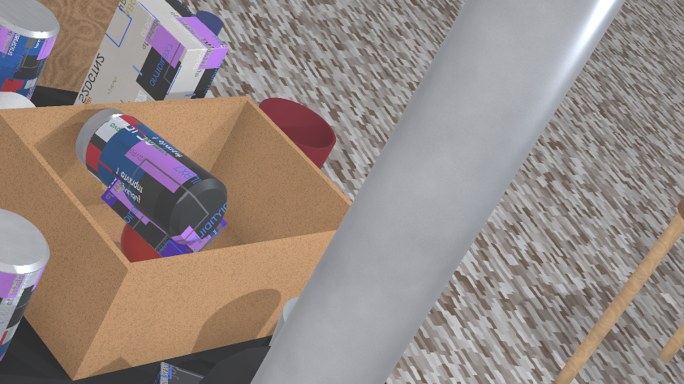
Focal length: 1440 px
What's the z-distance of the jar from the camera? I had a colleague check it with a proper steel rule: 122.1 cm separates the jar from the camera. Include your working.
Depth ≈ 122.1 cm, as given
So the depth is 122.1 cm.
